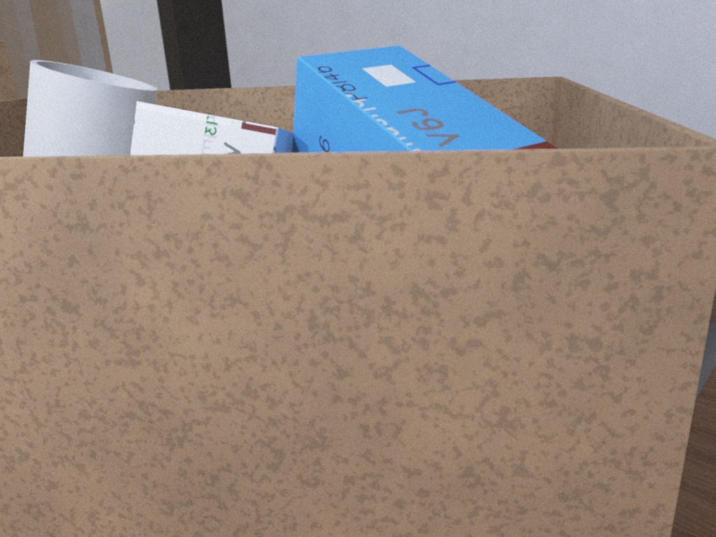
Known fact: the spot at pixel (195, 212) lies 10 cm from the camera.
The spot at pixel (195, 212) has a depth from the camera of 10 cm.
